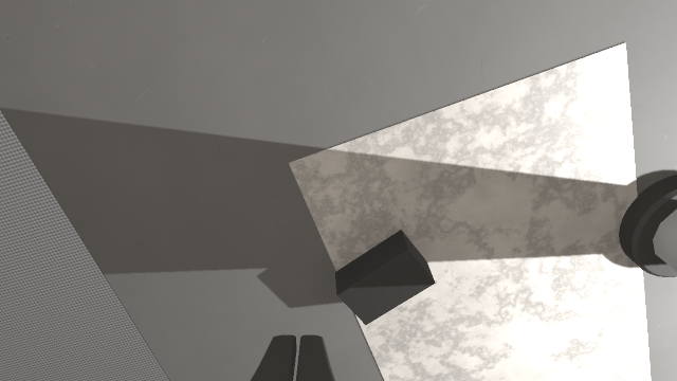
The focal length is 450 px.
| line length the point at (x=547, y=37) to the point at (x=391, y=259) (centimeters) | 19 |
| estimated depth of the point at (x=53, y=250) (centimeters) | 144 |
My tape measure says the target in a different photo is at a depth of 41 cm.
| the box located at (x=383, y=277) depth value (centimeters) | 36 |
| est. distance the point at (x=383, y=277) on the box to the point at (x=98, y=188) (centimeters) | 23 |
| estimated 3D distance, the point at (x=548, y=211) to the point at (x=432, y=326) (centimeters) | 15 |
